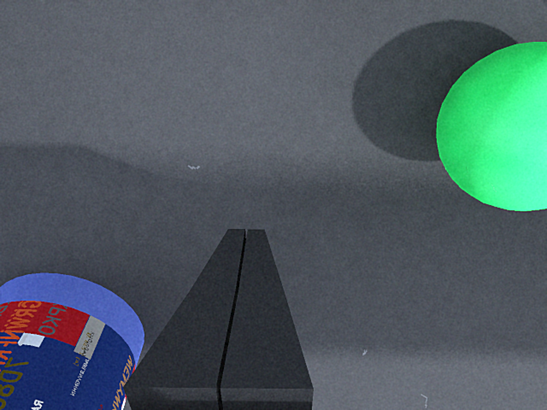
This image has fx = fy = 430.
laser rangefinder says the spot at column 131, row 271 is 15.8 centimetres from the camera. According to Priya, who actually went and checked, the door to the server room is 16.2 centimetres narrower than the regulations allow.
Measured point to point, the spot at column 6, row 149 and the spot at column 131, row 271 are 5.7 centimetres apart.
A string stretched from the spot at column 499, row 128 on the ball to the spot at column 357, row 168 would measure 4.8 centimetres.
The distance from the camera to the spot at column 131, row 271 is 15.8 centimetres.
